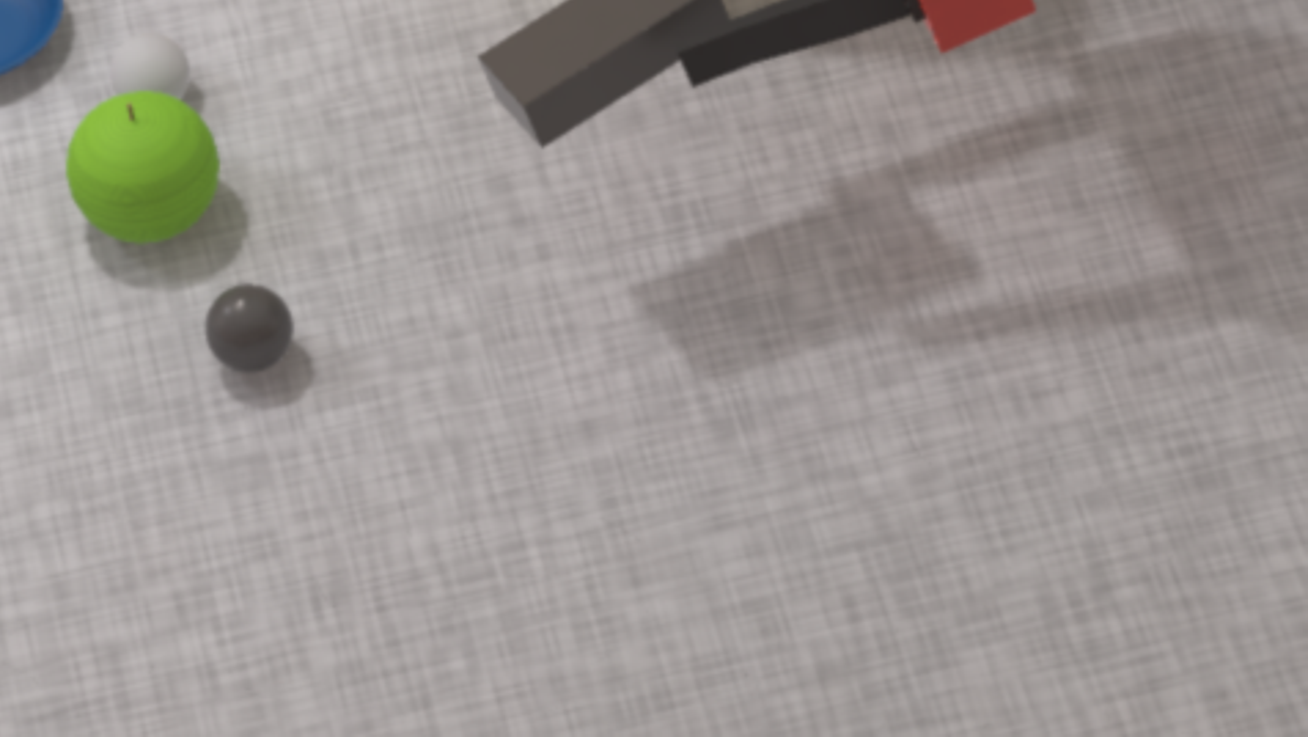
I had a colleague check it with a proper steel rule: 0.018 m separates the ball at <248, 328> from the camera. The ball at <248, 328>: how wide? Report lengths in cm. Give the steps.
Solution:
0.018 m can't be right, so I'll go by the picture.
Depth ~ 305.4 cm
Opposite edges: (219, 359), (281, 297)
Span in the image = sqrt((281 - 219)**2 + (359 - 297)**2) = 88 px
Focal length ~ 6410 px
Actual span = depth * span in the image / focal length = 305.4 * 88 / 6410 = 4.2 cm
